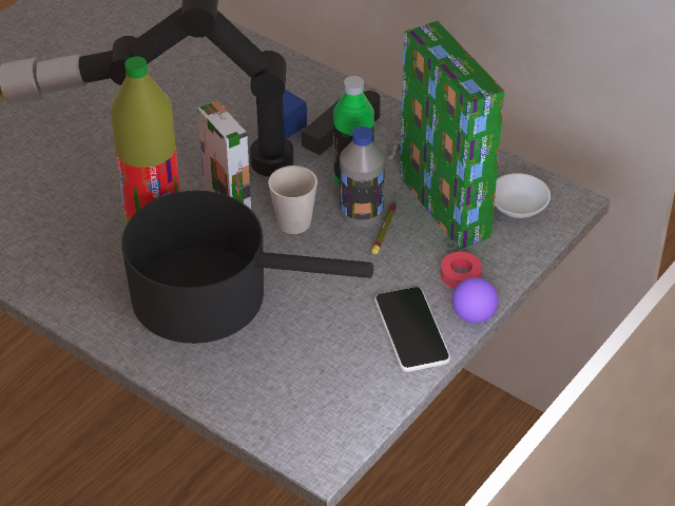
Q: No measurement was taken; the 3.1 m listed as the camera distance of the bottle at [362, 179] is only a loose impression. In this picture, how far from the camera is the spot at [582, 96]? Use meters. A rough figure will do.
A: 2.7
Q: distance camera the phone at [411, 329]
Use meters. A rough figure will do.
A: 2.3
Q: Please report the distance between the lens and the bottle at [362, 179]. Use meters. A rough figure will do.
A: 2.3
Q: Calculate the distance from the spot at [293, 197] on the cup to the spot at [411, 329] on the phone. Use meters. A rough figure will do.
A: 0.3
